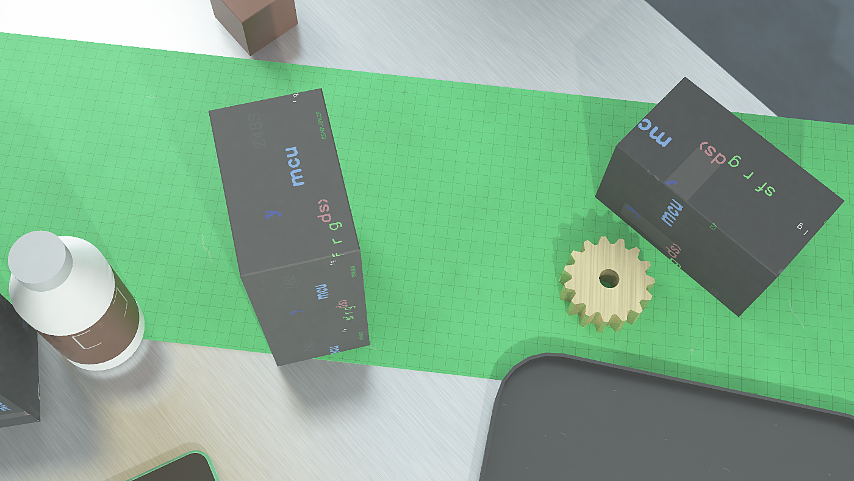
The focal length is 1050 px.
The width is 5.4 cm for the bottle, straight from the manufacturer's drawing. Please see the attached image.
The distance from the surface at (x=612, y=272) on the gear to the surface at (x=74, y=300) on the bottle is 33 cm.
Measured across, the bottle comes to 5.4 cm.
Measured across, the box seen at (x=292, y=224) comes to 6 cm.
